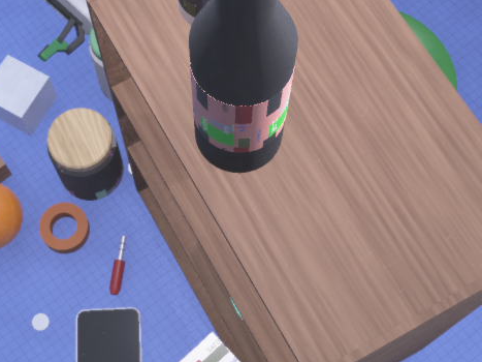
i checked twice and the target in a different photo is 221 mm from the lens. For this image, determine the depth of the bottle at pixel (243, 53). 484 mm
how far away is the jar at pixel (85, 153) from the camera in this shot 1017 mm
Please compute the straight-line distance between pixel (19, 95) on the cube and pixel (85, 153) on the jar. 140 mm
